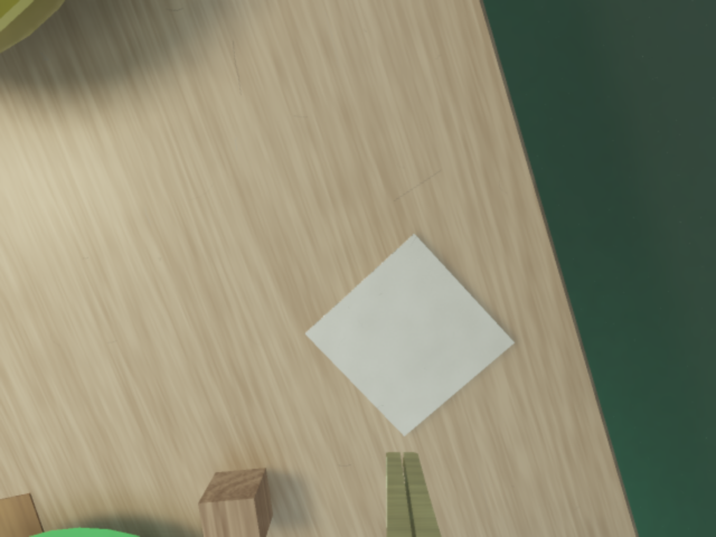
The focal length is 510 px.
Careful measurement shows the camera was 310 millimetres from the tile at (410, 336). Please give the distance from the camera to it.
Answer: 310 millimetres
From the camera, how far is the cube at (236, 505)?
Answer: 299 millimetres
